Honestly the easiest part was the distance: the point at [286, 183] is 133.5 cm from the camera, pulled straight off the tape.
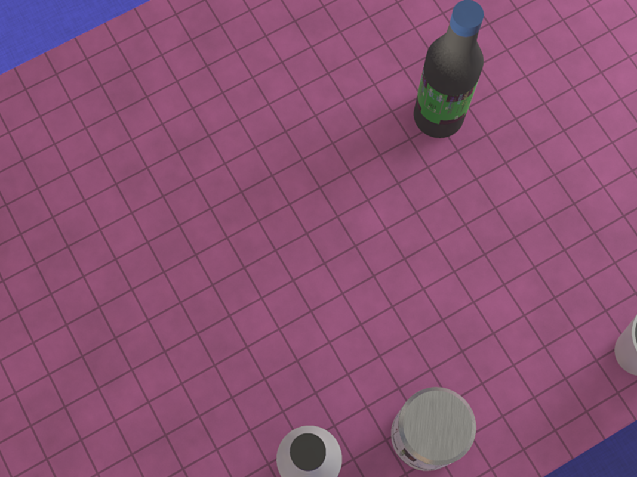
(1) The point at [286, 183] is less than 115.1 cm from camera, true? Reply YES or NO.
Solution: NO.
